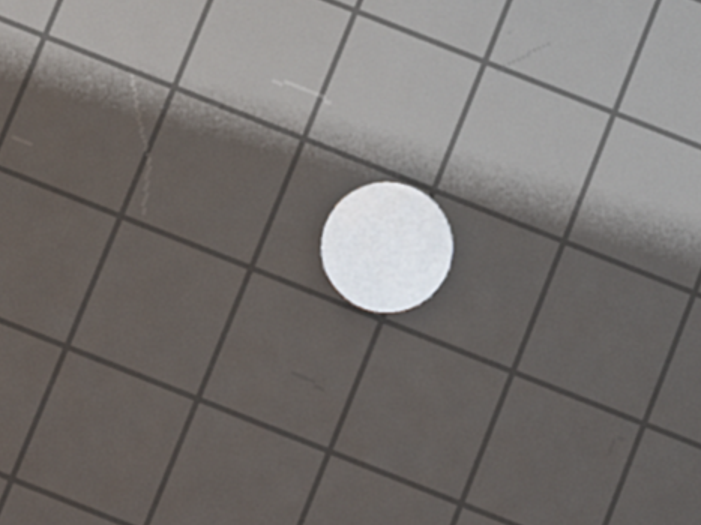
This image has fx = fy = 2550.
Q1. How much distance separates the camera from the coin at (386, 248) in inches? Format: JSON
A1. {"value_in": 14.5}

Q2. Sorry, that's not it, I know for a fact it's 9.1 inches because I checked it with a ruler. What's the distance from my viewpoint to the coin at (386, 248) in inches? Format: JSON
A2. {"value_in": 9.1}

